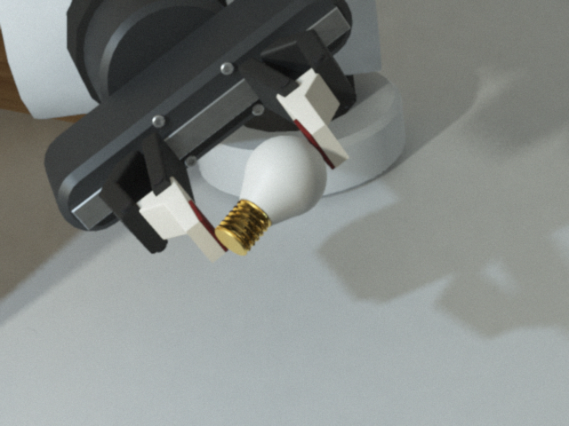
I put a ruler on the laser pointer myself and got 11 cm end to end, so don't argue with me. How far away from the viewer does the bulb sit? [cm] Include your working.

Actual span ≈ 4.2 cm
Opposite edges: (248, 250), (304, 140)
Apparent span = √((304 − 248)² + (250 − 140)²) = 123 px
Focal length ≈ 1220 px
Distance from the camera = focal length × actual span ÷ apparent span = 1220 × 4.2 ÷ 123 = 41.7 cm
